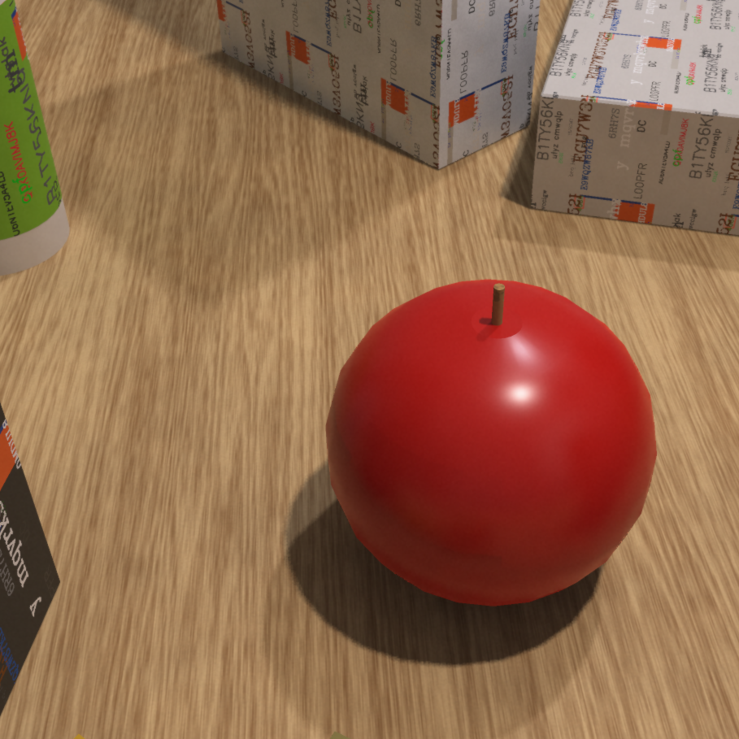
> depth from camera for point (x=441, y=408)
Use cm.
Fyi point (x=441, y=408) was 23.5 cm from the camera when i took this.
23.5 cm.
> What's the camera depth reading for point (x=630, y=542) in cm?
29.4 cm.
